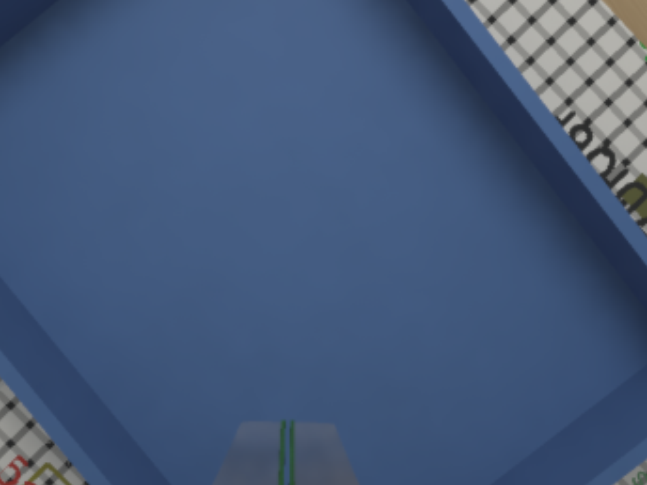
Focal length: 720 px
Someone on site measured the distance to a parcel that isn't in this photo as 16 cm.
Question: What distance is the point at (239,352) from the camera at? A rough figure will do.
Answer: Depth: 30 cm.

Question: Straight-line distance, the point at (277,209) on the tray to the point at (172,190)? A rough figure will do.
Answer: Somewhere around 4 cm.

